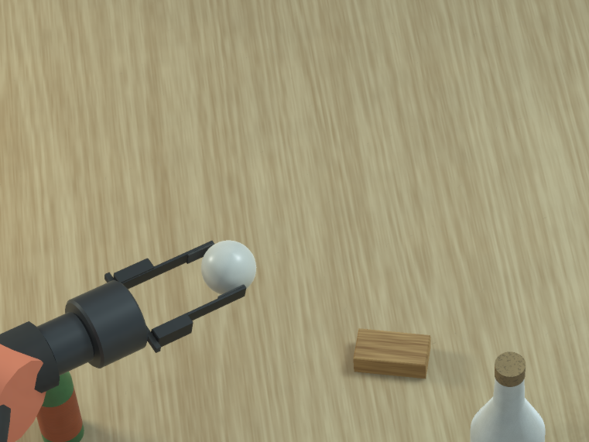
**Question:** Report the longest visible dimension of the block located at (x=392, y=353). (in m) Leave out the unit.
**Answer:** 0.08

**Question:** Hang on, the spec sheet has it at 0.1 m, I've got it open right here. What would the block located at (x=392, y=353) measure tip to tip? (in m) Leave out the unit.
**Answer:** 0.1

